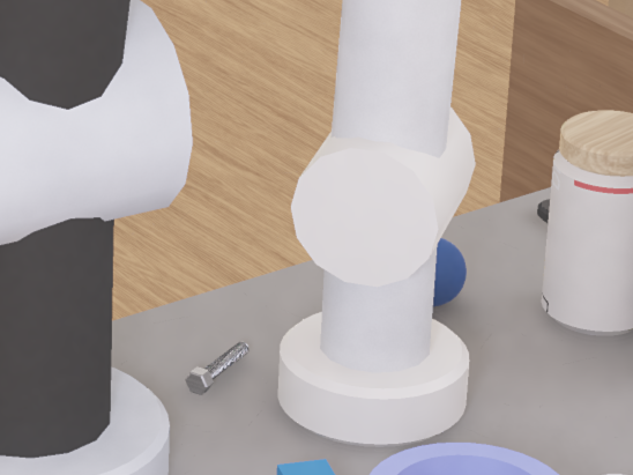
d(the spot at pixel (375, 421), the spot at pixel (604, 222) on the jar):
19 centimeters
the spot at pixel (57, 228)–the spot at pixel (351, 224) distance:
17 centimeters
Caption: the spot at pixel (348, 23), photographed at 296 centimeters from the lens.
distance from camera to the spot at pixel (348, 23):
296 centimeters
